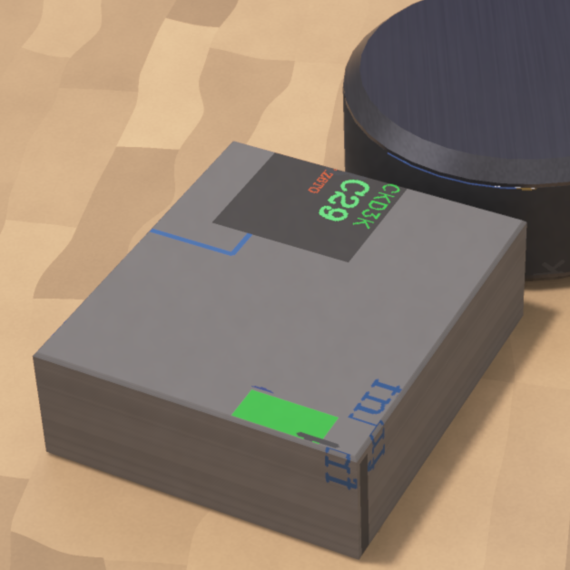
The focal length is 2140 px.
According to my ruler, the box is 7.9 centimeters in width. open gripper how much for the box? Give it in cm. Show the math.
True size = 7.9 cm (given)
Answer: 7.9 cm
